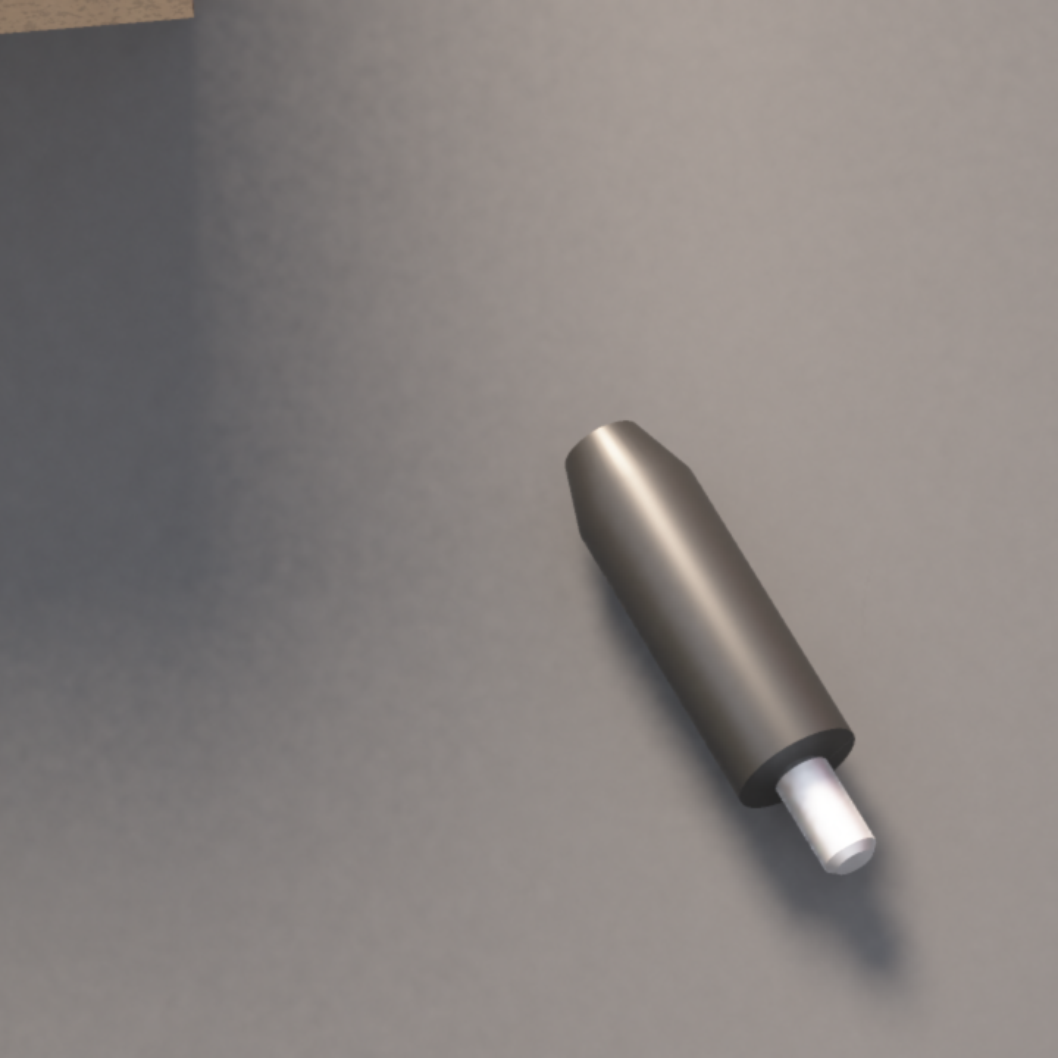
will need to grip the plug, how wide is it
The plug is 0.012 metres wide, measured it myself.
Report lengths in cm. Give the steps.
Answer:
True size = 1.2 cm (from the question)
Answer: 1.2 cm
